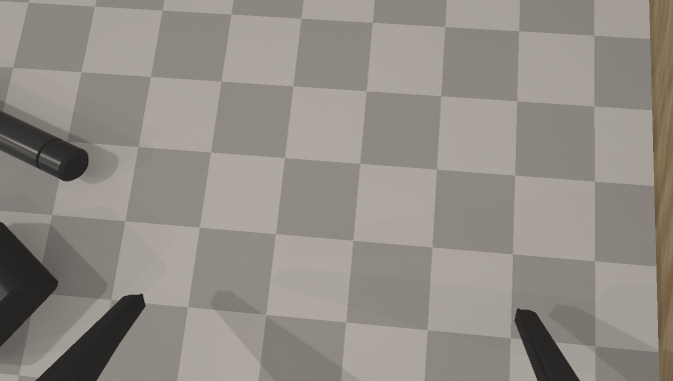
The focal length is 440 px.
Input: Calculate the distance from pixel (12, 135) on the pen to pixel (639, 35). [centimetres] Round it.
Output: 19 centimetres
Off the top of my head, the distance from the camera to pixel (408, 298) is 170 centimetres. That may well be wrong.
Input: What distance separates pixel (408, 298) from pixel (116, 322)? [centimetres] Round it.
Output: 7 centimetres
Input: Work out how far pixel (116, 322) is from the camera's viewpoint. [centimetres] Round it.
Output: 11 centimetres
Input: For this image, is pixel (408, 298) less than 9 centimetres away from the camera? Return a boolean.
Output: false
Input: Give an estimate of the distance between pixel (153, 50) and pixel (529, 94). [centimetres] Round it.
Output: 12 centimetres
